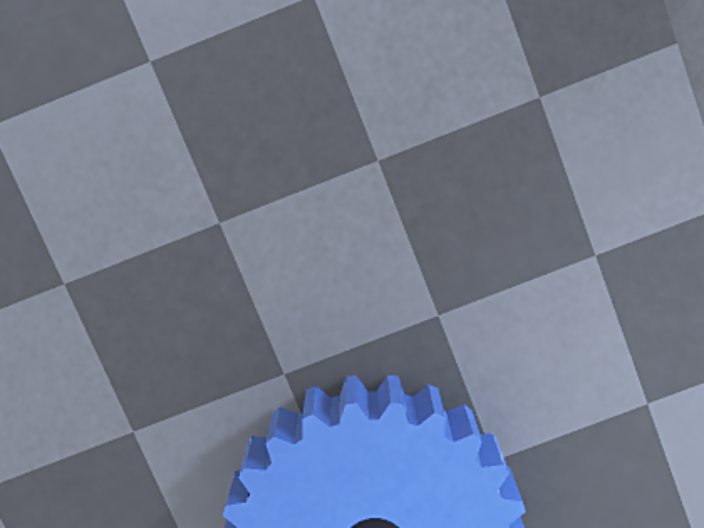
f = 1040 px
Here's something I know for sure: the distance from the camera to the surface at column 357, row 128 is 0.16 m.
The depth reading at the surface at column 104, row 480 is 0.172 m.
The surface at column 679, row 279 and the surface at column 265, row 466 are 0.072 m apart.
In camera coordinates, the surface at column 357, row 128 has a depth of 0.16 m.
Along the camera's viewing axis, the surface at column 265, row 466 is 0.159 m out.
